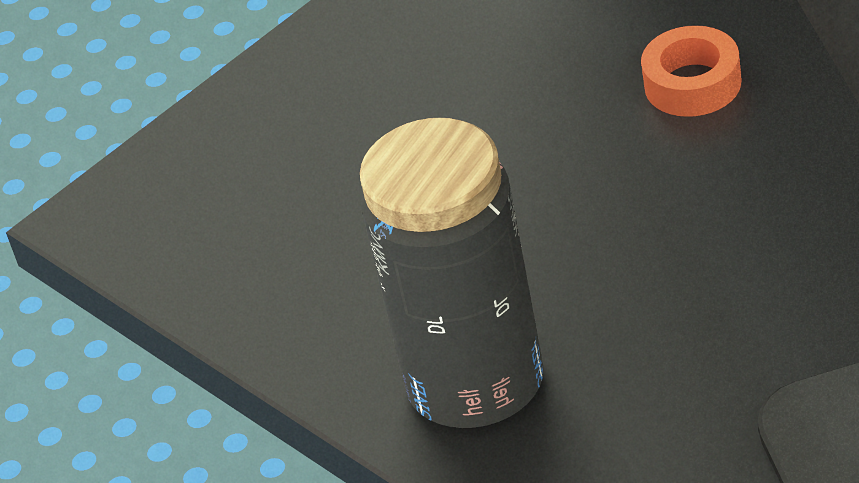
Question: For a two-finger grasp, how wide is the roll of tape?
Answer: 5.2 cm

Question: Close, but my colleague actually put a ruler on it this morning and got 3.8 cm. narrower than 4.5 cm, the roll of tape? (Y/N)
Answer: Y

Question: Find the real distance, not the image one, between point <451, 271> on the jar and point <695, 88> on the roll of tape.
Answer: 19 cm

